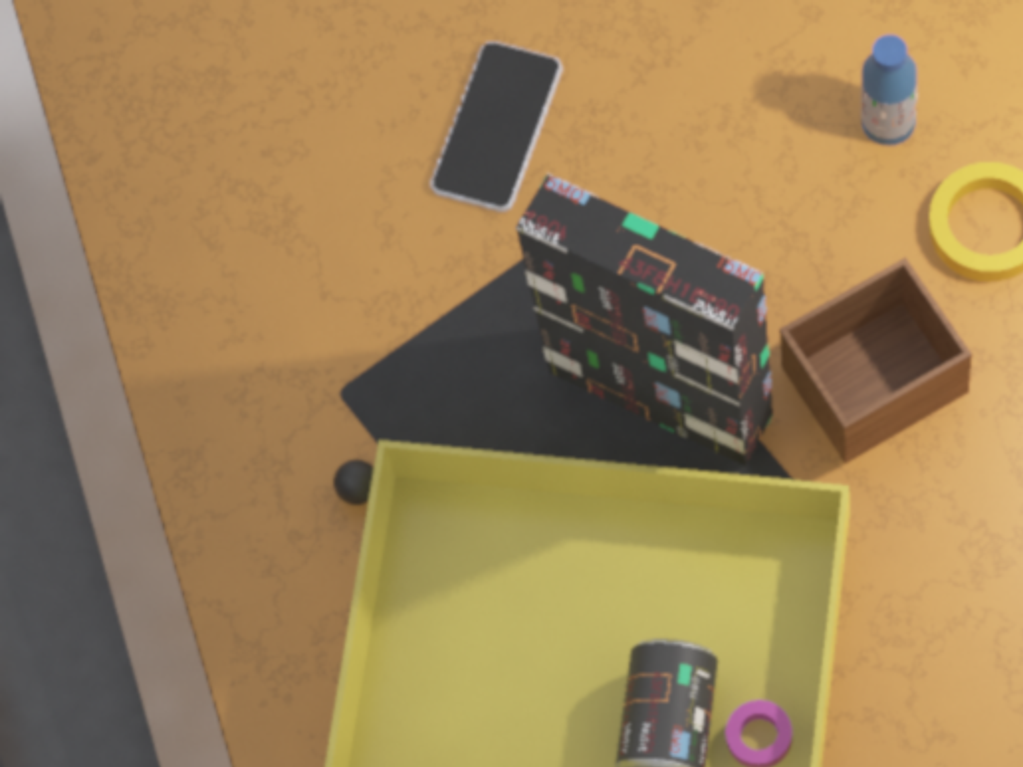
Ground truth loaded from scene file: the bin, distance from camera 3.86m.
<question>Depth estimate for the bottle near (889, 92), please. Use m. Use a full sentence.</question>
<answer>The range from the camera to the bottle near (889, 92) is 3.84m.</answer>
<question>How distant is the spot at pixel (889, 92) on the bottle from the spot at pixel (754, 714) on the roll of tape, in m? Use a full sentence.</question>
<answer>The segment joining the spot at pixel (754, 714) on the roll of tape and the spot at pixel (889, 92) on the bottle has a length of 0.74m.</answer>
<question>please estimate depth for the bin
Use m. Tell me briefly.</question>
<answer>Measured from the camera, the bin is 3.86m away.</answer>
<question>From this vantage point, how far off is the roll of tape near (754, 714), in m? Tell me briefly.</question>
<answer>The roll of tape near (754, 714) sits 3.69m from the camera.</answer>
